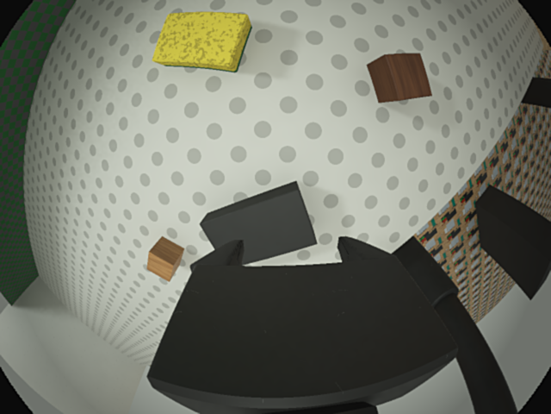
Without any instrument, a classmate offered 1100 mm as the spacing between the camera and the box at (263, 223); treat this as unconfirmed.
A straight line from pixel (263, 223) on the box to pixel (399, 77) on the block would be 187 mm long.
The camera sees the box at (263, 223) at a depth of 194 mm.
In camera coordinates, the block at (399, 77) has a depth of 118 mm.
